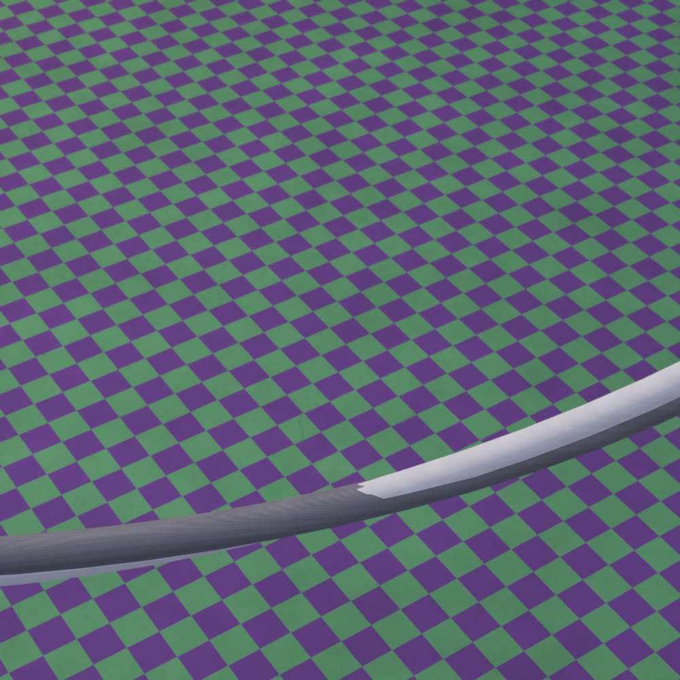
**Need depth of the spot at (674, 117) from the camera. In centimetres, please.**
107.7 centimetres

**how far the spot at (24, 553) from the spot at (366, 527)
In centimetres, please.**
33.3 centimetres

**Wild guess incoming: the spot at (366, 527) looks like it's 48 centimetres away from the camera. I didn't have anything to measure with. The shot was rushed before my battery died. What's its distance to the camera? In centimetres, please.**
77.2 centimetres

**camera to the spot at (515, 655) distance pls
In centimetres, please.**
71.3 centimetres

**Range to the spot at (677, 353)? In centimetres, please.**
88.2 centimetres

